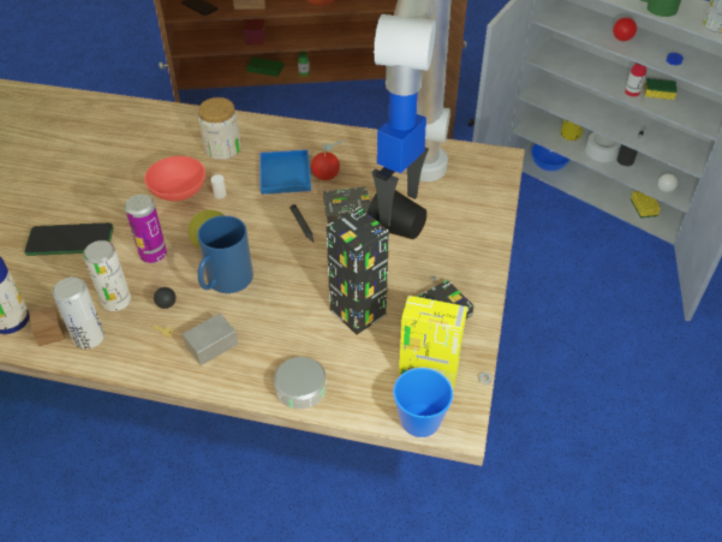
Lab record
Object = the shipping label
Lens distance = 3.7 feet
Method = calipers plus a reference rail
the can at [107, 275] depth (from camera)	4.4 feet.
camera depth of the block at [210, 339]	4.3 feet.
